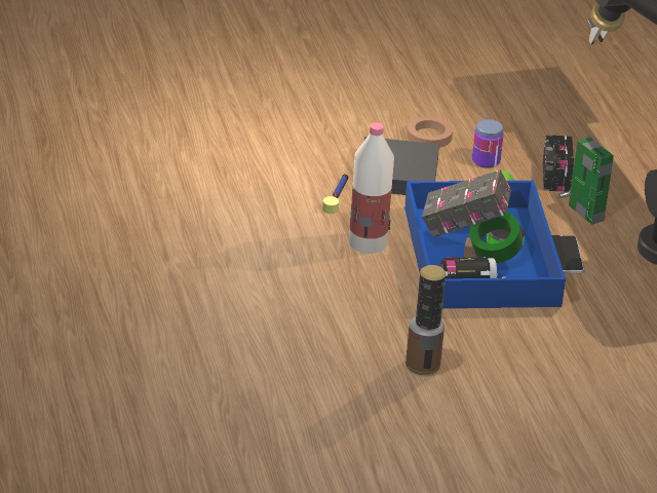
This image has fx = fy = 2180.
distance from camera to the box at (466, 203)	4.9 meters
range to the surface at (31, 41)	5.7 meters
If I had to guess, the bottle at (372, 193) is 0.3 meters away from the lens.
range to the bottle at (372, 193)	4.8 meters
